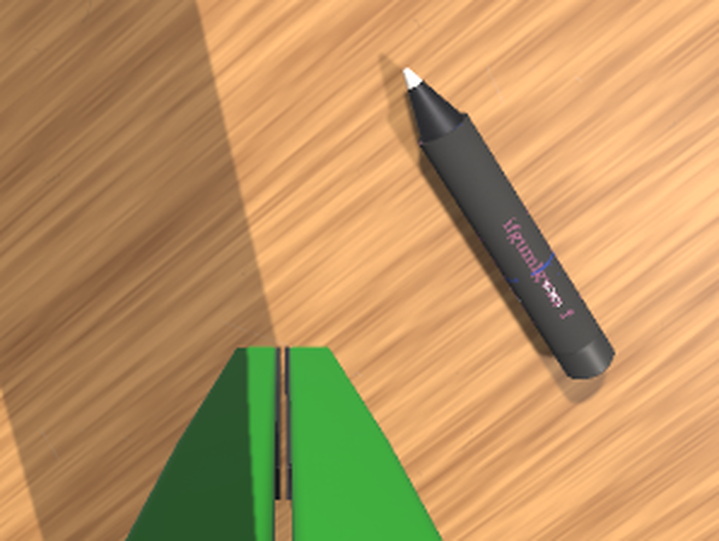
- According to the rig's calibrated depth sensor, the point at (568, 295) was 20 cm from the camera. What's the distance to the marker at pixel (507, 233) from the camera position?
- The camera sees the marker at pixel (507, 233) at a depth of 19.2 cm.
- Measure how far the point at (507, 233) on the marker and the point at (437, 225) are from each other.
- The straight-line distance between the point at (507, 233) on the marker and the point at (437, 225) is 1.9 cm.
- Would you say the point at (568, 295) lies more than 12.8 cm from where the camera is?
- yes
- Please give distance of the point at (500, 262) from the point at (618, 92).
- Between the point at (500, 262) and the point at (618, 92), the distance is 4.9 cm.
